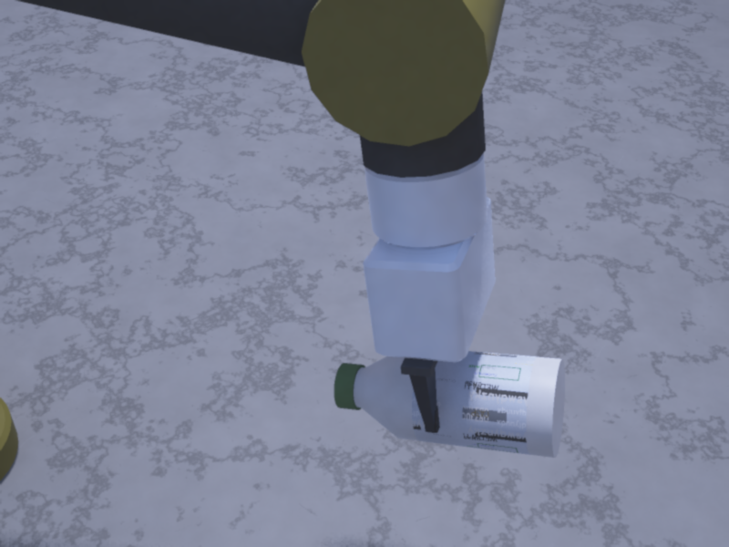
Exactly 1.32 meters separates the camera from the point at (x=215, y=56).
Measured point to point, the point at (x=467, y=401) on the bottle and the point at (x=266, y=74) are 0.888 meters apart.
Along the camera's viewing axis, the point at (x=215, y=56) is 1.32 meters out.
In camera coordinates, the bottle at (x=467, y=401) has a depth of 0.502 meters.
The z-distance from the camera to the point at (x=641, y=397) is 0.796 meters.
